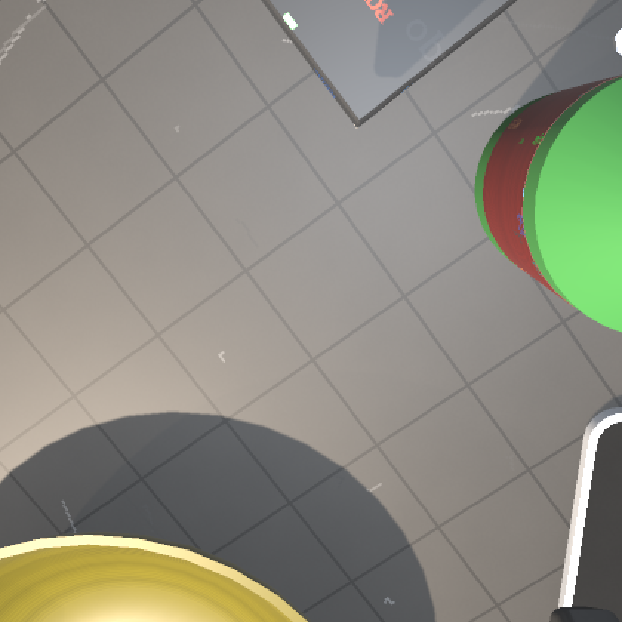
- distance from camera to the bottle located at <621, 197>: 0.14 m
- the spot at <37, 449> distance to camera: 0.25 m
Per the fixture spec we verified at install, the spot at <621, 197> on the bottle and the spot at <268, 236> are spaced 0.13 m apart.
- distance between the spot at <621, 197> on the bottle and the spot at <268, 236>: 0.13 m
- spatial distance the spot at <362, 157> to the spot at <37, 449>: 0.15 m
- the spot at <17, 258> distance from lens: 0.26 m
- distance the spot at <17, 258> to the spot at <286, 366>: 0.1 m
